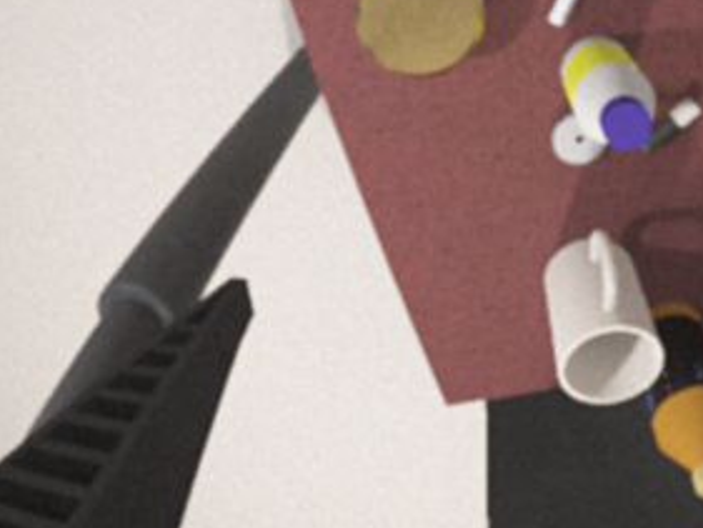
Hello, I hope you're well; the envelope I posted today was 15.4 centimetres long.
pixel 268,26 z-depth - 122.3 centimetres.
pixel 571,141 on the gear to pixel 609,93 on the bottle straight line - 10.4 centimetres.
